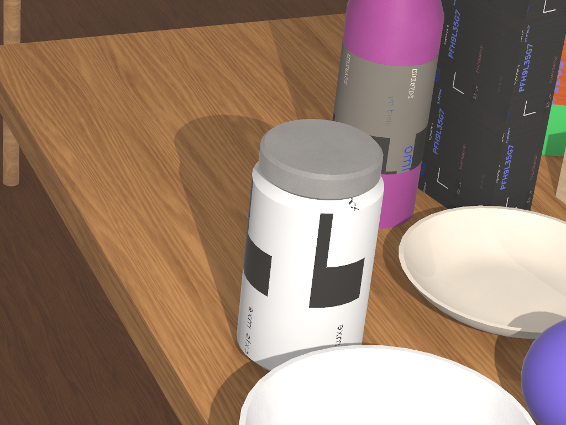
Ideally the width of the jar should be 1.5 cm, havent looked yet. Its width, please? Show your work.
Depth ≈ 84.3 cm
Endpoints: (245, 240), (374, 252)
Size in pixels = sqrt((374 - 245)^2 + (252 - 240)^2) = 130 px
Focal length ≈ 1580 px
Real size = depth * size in pixels / focal length = 84.3 * 130 / 1580 = 6.9 cm
